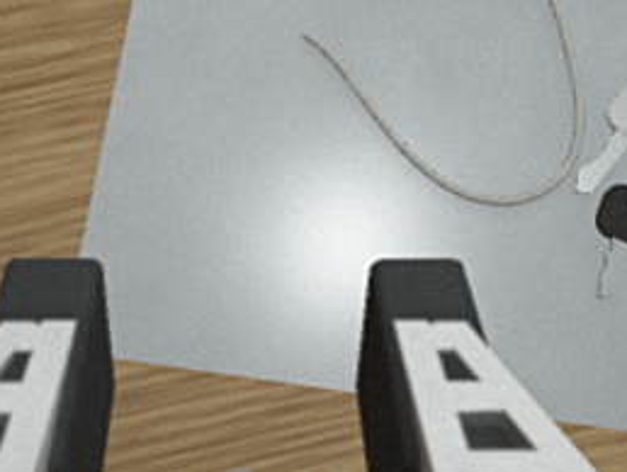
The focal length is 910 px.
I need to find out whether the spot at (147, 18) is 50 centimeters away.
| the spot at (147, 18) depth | 38.1 centimeters |
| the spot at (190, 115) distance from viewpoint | 37.1 centimeters |
